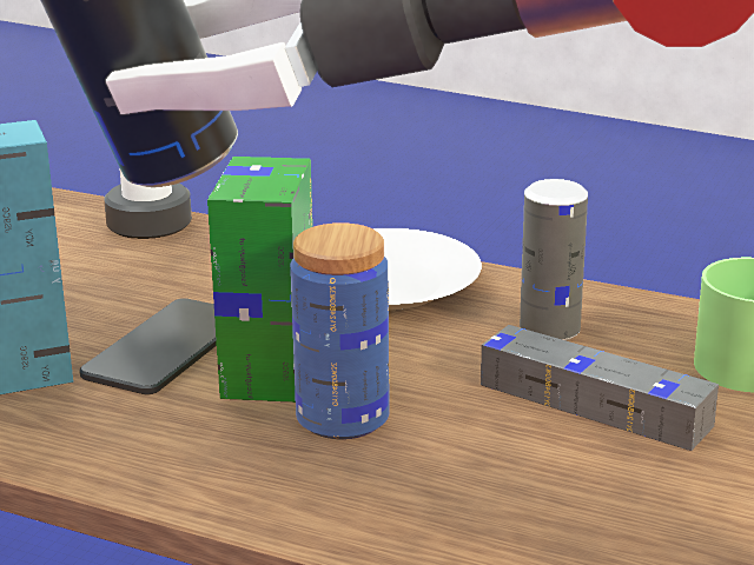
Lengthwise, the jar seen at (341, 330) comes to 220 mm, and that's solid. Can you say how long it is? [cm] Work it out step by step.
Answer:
Physical span = 22.0 cm (your figure)
There's nothing to calculate: the length is 22.0 cm.
